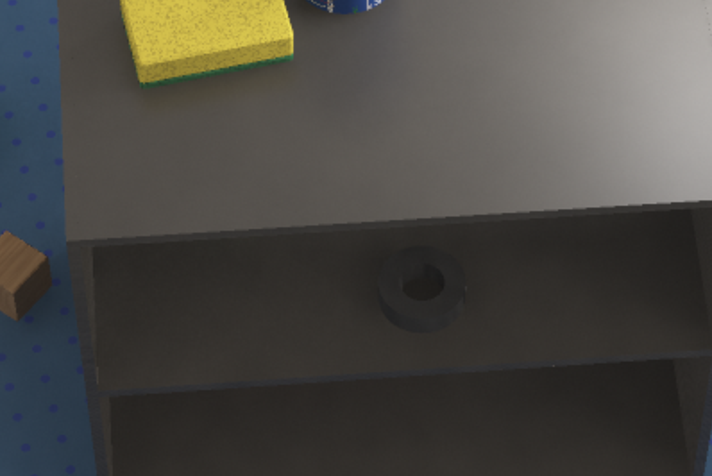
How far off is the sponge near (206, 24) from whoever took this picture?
2.2 metres
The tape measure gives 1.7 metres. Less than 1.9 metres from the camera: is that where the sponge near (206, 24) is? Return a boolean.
true
